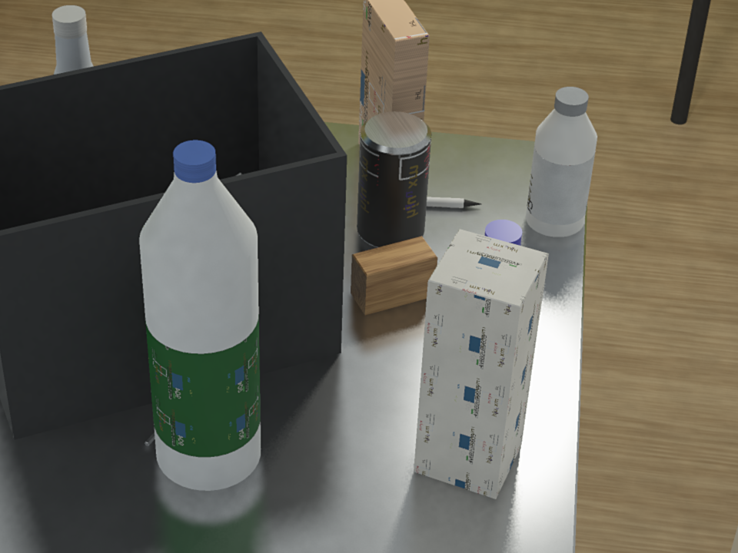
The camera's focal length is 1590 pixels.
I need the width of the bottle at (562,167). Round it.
~5 cm
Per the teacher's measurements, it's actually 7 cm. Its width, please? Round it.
7 cm
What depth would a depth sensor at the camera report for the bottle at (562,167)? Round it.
~190 cm
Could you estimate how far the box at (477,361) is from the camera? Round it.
~154 cm
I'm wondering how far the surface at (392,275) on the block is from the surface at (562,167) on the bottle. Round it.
~25 cm
